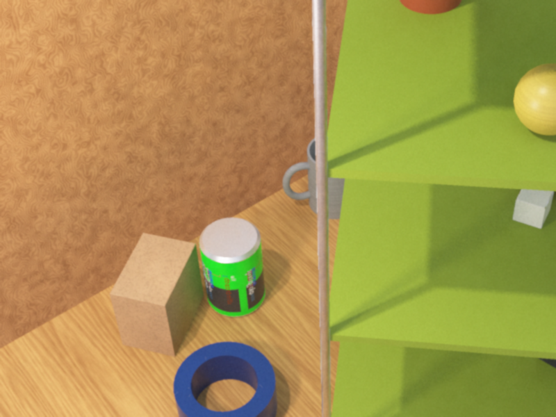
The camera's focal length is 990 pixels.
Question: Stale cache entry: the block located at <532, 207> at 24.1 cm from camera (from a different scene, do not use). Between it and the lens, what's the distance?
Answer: About 100.7 cm.

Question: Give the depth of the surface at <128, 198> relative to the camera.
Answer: About 146.5 cm.

